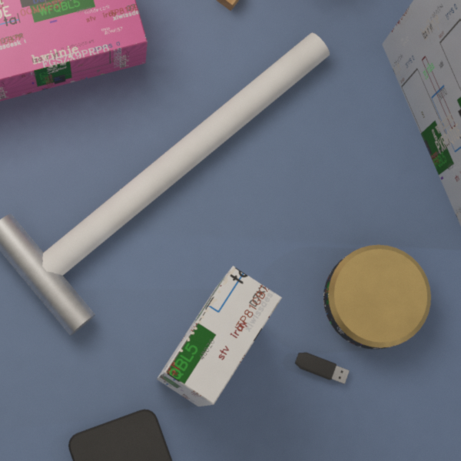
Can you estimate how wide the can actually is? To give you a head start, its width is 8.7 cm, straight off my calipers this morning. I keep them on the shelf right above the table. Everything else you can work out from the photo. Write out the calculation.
True span = 8.7 cm (your figure)
Answer: 8.7 cm
